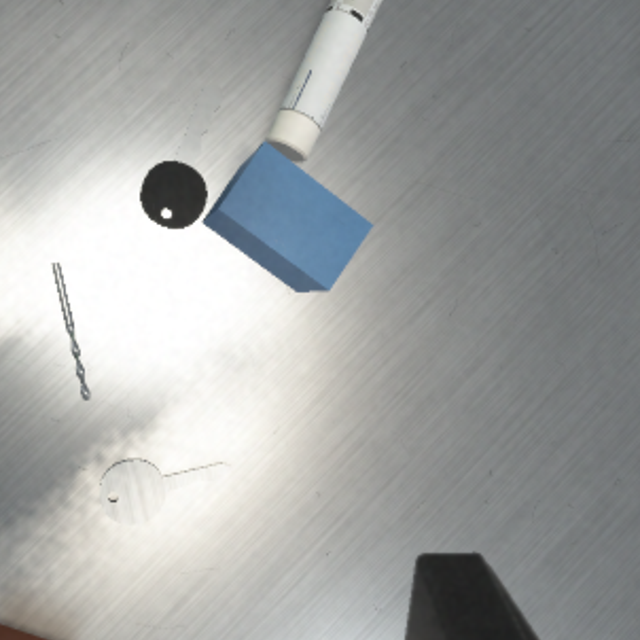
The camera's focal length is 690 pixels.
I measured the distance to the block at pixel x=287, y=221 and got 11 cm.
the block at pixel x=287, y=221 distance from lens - 11 cm
